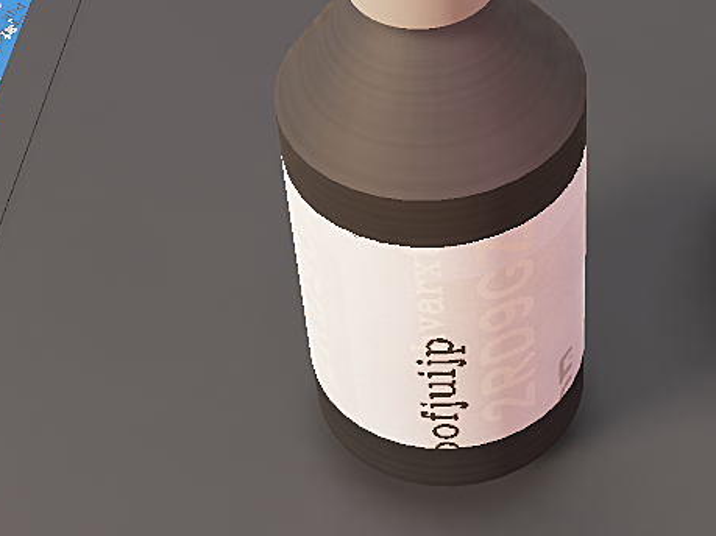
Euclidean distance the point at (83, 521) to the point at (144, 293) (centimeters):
6.8
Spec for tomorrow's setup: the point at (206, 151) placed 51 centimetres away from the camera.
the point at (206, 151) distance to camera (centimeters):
53.3
